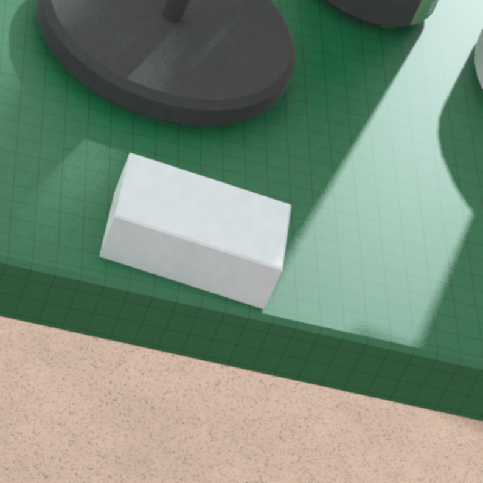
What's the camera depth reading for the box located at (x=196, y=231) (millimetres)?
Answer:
842
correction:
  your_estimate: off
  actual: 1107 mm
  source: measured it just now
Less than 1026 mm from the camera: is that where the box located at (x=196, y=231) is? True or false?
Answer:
false
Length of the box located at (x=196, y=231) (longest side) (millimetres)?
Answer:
86
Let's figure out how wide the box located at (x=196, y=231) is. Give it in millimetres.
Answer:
55
